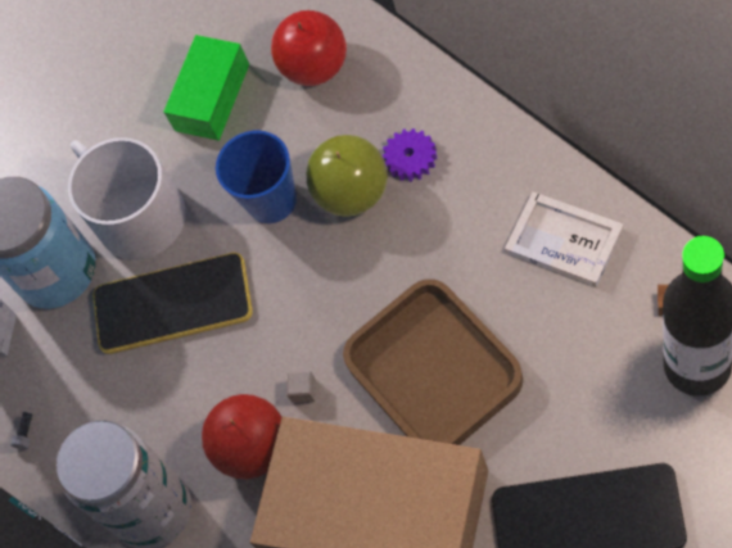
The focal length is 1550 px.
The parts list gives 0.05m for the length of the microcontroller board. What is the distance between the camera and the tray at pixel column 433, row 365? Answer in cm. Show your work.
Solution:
Actual size ~ 14.3 cm
Edge pixels: (383, 310), (484, 423)
Size in the image = sqrt((484 - 383)**2 + (423 - 310)**2) = 152 px
Depth = focal length * actual size / size in the image = 1550 * 14.3 / 152 = 145.8 cm
